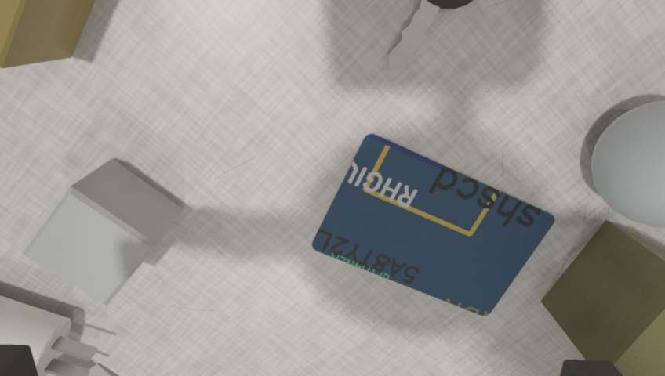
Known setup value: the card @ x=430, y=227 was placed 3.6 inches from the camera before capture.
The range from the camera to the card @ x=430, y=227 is 3.6 inches.
